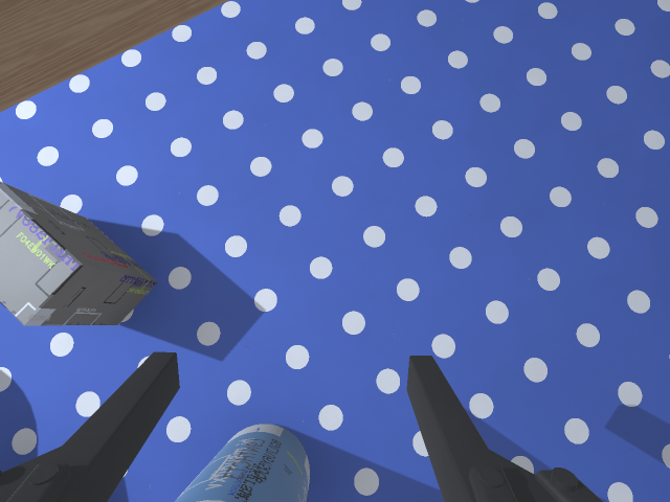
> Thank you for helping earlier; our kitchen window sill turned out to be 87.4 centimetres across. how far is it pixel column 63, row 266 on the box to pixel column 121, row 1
Approximately 141.5 centimetres.
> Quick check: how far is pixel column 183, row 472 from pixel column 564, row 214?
Approximately 28.4 centimetres.
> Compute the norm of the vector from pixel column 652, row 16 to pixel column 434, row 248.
Approximately 24.3 centimetres.
